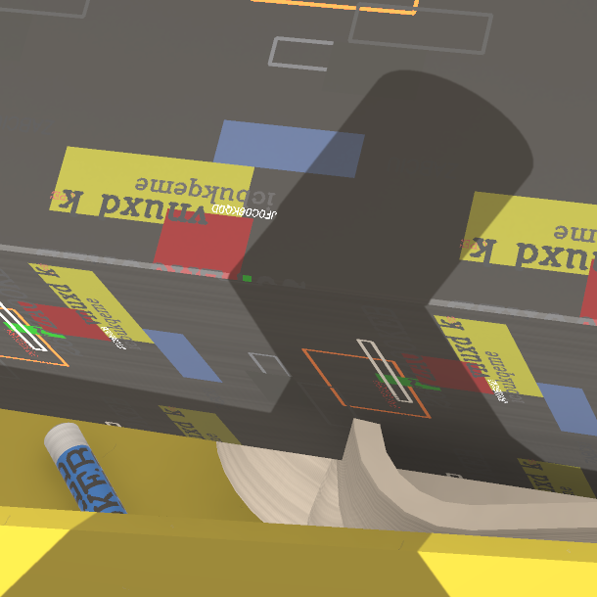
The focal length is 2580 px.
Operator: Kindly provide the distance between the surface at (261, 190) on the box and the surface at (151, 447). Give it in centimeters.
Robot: ~26 centimeters
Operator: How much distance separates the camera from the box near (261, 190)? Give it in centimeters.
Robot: ~45.2 centimeters
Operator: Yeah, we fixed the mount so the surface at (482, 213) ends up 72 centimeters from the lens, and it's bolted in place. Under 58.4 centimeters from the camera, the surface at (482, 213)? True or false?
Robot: false
